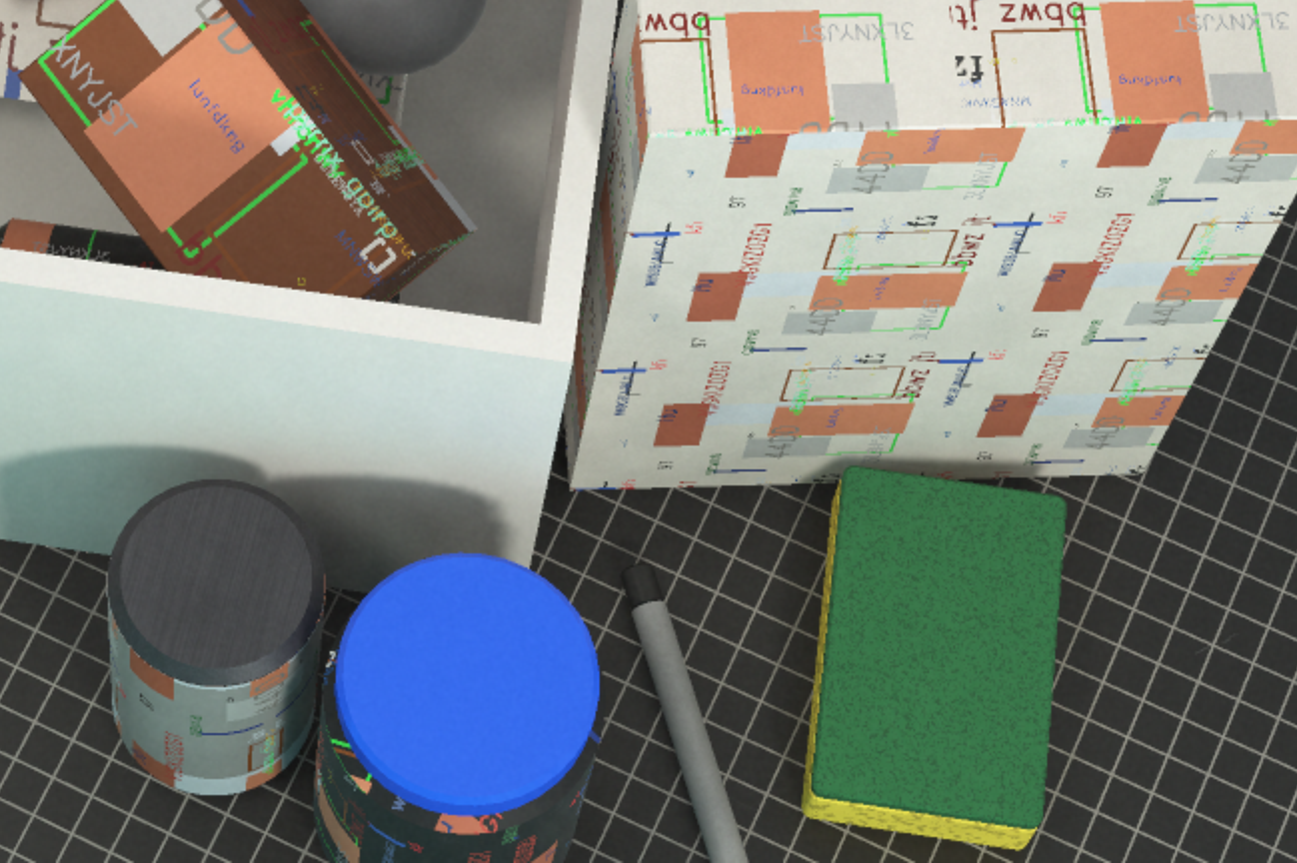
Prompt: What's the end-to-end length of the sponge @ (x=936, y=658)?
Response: 12 cm

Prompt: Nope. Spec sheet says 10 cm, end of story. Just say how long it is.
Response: 10 cm

